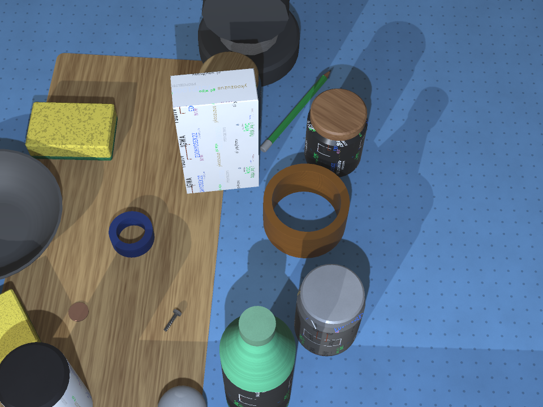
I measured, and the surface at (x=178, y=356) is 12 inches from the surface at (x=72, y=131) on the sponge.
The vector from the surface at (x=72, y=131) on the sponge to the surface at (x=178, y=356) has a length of 12 inches.
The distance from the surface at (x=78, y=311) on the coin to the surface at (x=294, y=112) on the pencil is 14 inches.
